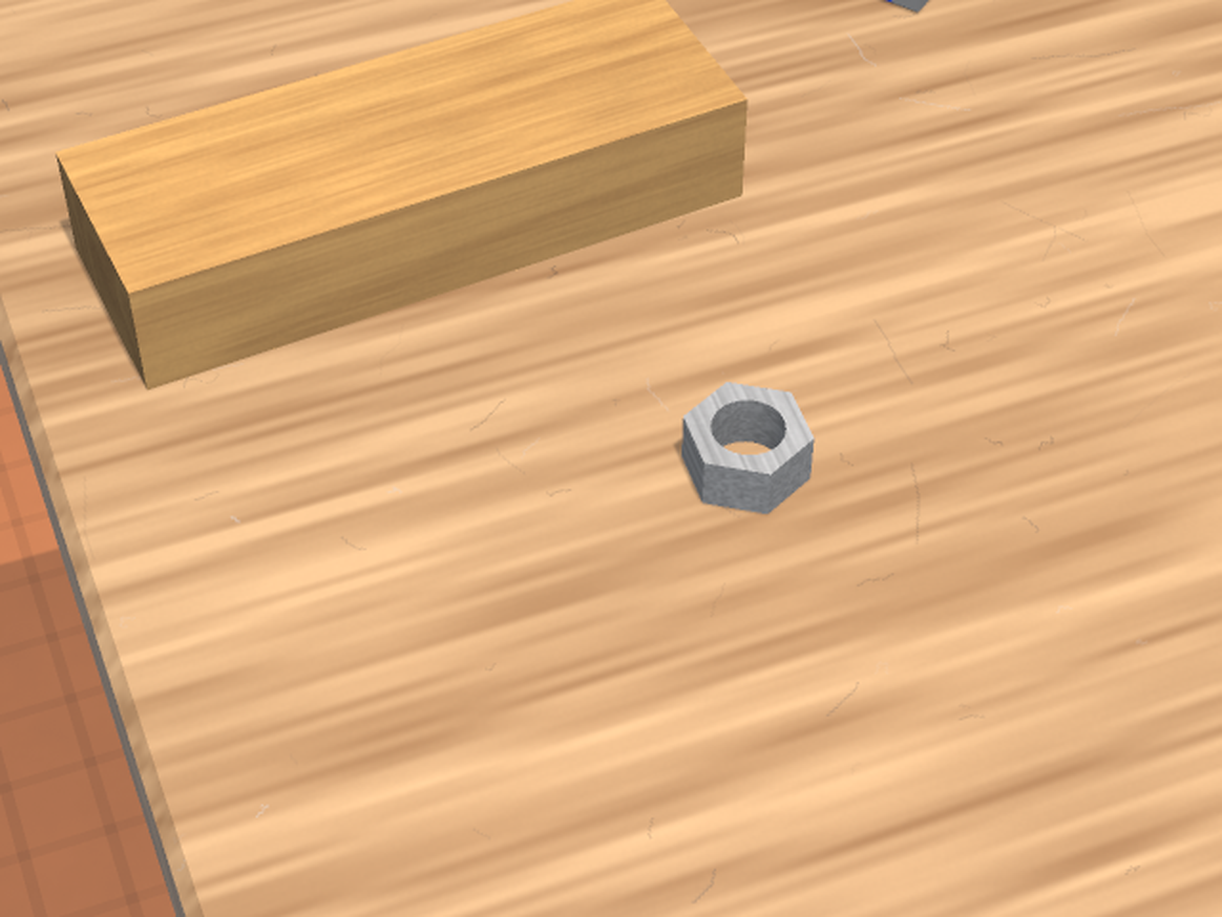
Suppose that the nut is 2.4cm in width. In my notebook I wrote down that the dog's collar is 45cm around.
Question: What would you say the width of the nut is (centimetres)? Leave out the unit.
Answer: 2.4

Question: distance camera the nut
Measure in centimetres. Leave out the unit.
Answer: 46.2

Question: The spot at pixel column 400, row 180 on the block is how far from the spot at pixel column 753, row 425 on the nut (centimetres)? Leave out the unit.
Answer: 8.5

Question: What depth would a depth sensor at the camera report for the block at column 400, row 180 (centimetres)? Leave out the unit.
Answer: 47.7

